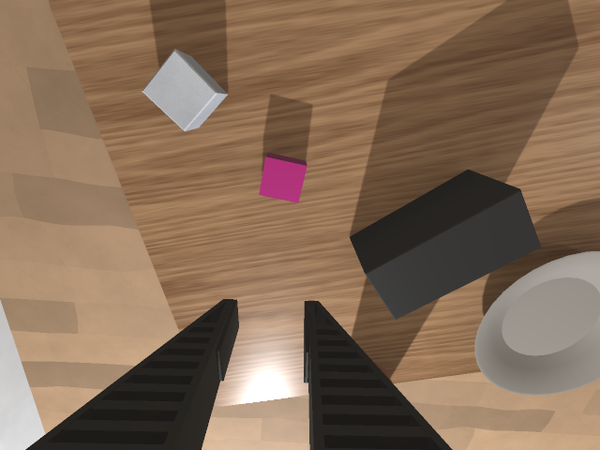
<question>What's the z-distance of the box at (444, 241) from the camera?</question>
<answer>205mm</answer>
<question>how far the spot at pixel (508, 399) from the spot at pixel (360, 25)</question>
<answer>439mm</answer>
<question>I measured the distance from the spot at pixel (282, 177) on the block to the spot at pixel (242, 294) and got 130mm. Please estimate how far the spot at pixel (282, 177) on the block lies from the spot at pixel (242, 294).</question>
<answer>130mm</answer>
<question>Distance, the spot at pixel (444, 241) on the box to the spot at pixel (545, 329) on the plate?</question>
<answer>216mm</answer>
